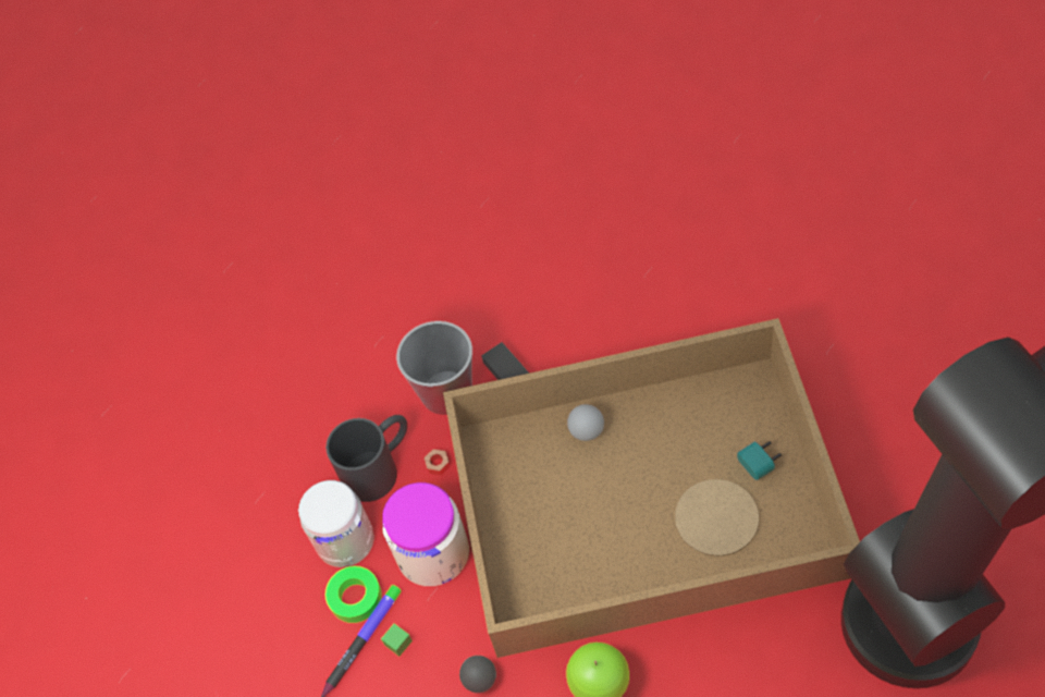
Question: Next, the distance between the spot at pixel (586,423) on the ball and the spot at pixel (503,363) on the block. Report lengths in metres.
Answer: Approx. 0.15 m.

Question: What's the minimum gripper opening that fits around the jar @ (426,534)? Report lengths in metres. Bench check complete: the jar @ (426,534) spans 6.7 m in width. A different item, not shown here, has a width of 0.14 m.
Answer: That 6.7 m doesn't fit this picture. I'd estimate 0.08 m.

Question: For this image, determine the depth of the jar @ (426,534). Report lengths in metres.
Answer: Approx. 1.42 m.

